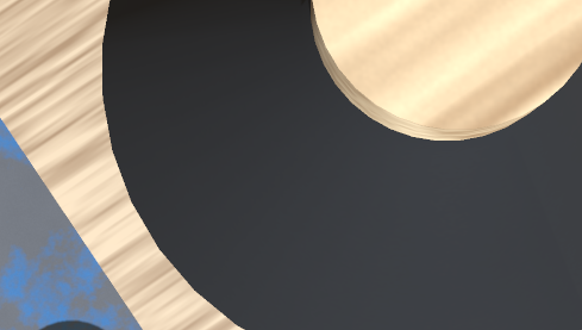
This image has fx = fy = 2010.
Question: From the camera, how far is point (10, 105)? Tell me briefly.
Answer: Roughly 20.4 inches from the viewpoint.

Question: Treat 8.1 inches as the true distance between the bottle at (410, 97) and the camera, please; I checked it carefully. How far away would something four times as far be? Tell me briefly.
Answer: That comes to 32.4 inches.

